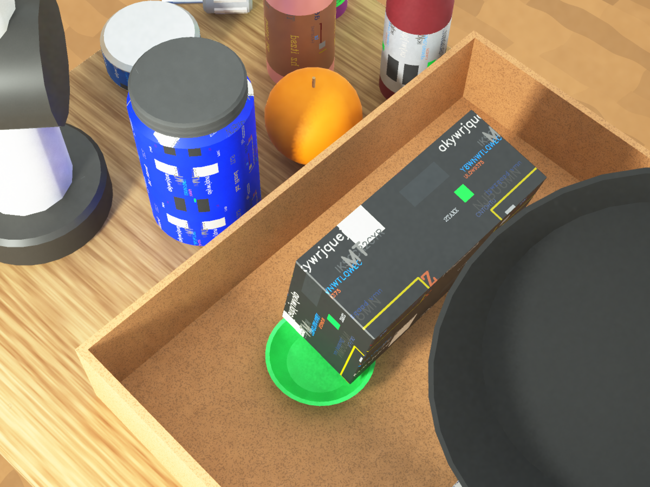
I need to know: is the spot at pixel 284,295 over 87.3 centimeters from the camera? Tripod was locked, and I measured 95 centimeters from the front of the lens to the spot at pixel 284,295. yes
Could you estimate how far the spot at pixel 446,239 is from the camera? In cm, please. ~80.6 centimeters
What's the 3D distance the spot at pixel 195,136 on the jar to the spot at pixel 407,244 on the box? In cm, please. ~20.1 centimeters
